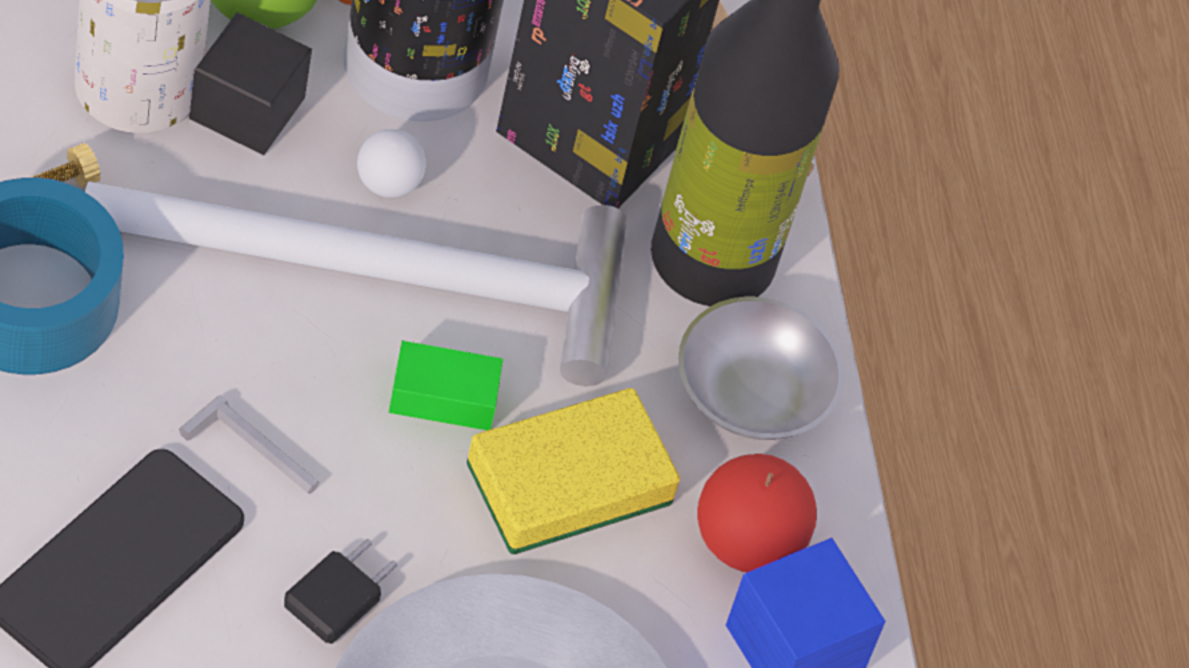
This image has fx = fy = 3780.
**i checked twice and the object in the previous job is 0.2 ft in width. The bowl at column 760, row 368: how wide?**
0.3 ft

